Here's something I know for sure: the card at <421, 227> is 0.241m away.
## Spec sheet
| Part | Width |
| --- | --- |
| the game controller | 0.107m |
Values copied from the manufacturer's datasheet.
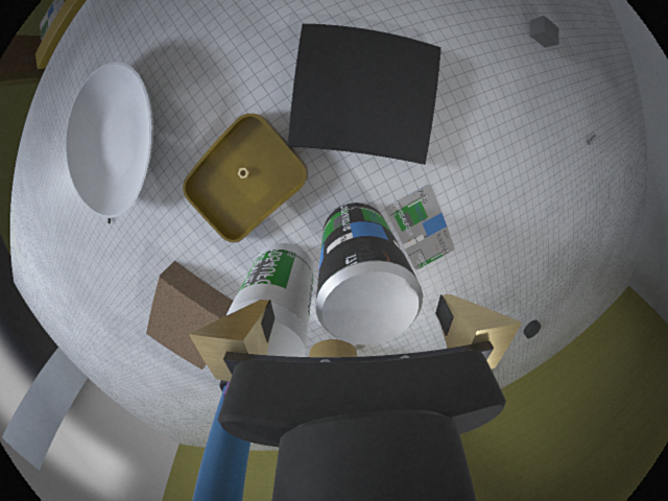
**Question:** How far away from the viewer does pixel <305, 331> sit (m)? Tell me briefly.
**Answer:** Depth: 0.175m.

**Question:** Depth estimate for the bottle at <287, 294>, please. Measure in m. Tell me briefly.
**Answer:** That's 0.18m.

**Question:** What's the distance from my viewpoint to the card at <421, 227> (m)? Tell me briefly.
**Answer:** It's 0.241m, as stated.

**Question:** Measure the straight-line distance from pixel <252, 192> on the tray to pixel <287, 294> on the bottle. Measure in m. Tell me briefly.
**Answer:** I get 0.11m.

